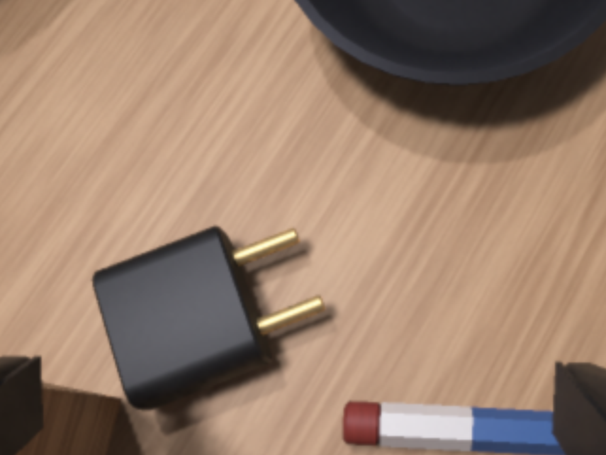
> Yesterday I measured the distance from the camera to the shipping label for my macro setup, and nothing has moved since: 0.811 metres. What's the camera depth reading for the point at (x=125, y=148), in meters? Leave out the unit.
0.221
